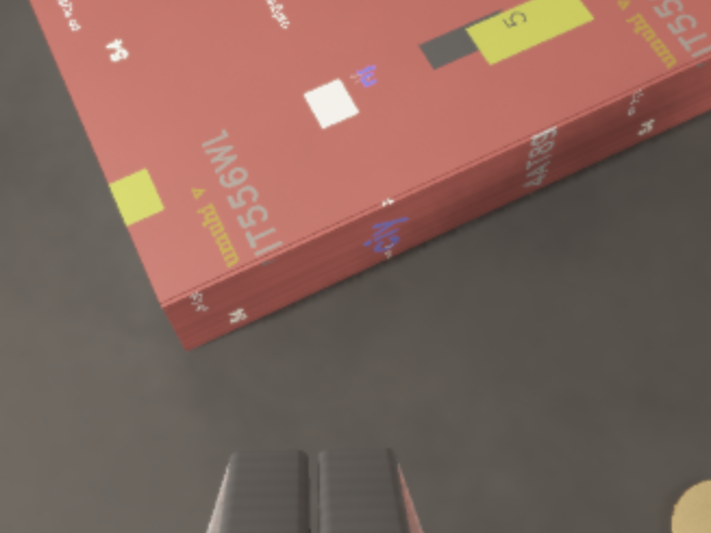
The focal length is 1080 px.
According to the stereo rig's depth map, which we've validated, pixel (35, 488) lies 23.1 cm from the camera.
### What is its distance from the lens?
23.1 cm.

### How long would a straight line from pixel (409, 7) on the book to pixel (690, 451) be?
Approximately 11.4 cm.

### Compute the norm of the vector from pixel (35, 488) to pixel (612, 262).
Approximately 13.6 cm.

